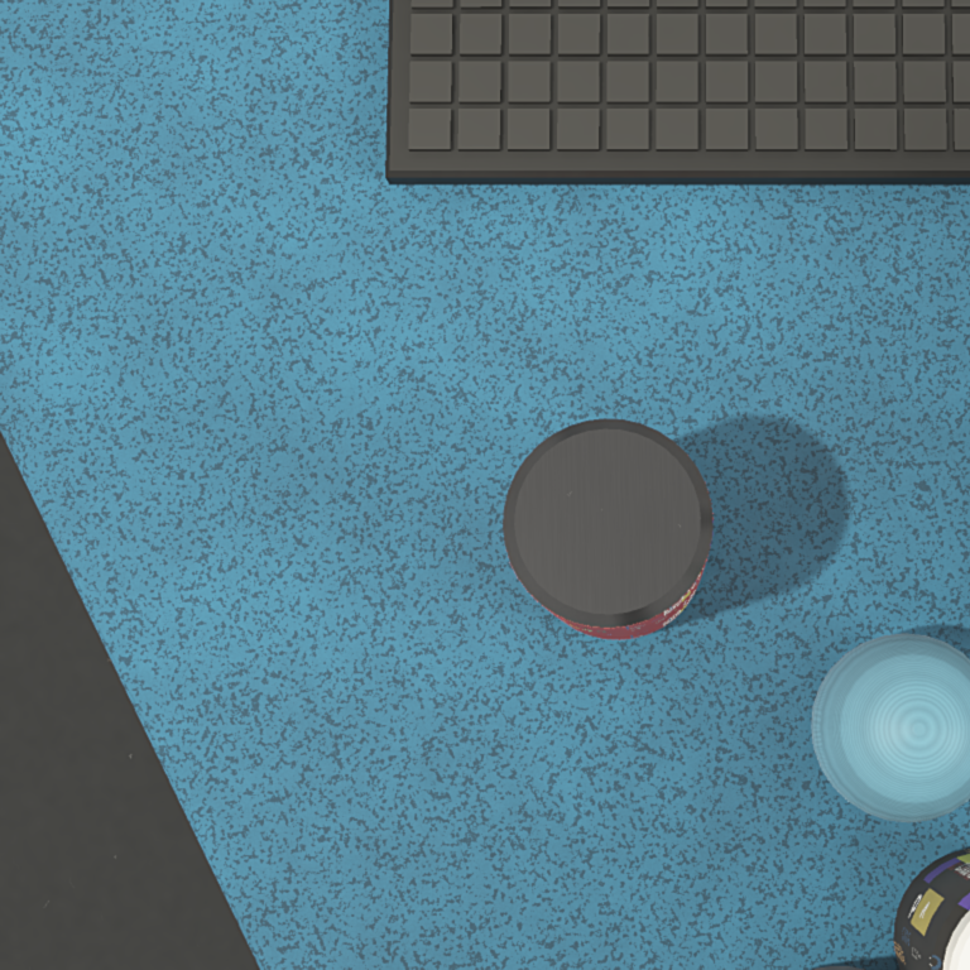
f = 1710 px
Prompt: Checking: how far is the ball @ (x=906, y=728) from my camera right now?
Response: 578 mm.

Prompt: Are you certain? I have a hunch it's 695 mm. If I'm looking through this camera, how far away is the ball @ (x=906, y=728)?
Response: 578 mm.

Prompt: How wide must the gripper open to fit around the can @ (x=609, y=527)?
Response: 69 mm.

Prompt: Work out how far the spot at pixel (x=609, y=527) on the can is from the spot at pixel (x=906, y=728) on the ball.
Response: 130 mm.

